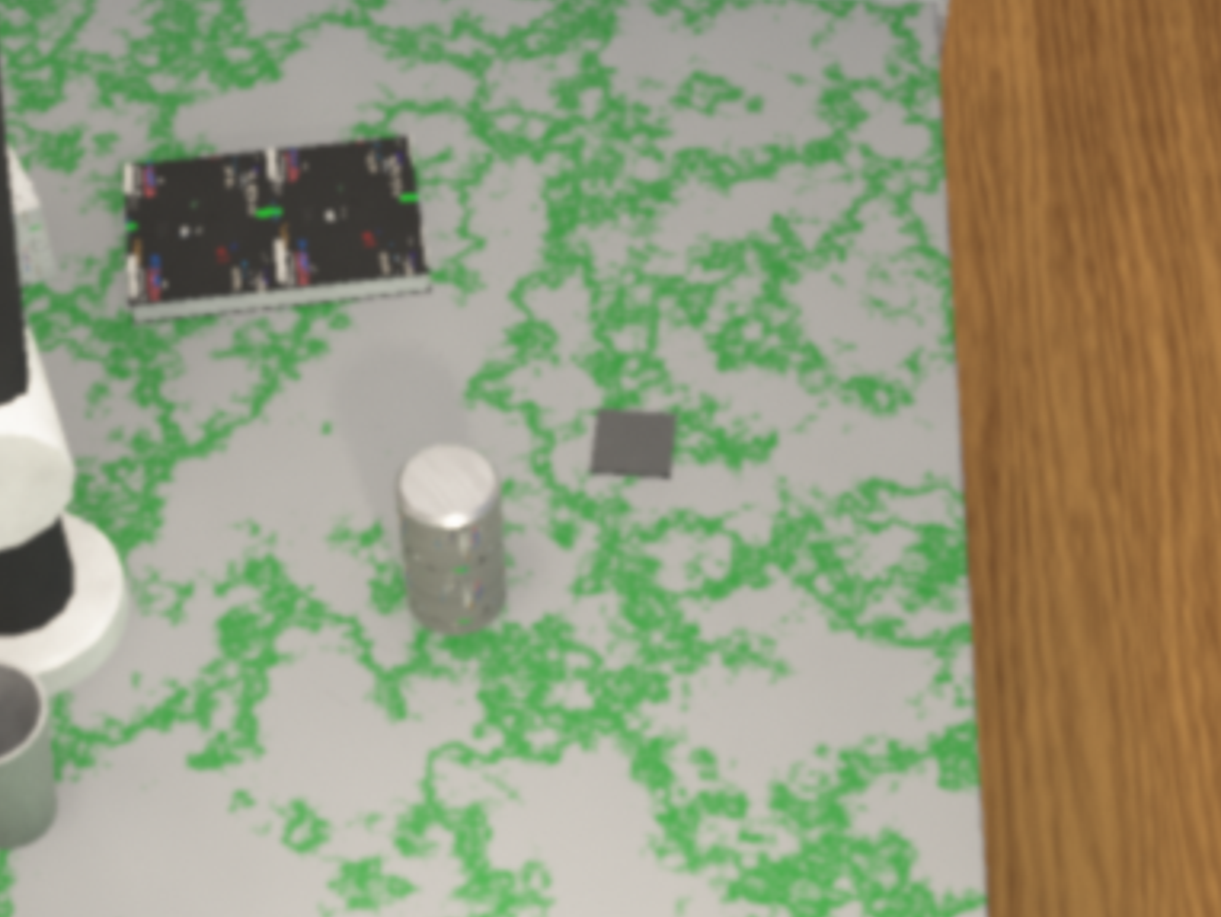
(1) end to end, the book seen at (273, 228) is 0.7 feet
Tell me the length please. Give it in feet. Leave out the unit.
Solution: 0.7
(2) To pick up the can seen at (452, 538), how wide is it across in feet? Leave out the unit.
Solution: 0.2
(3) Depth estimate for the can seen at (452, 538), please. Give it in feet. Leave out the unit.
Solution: 5.2
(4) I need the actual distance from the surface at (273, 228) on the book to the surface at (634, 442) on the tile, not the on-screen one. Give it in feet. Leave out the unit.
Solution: 1.1
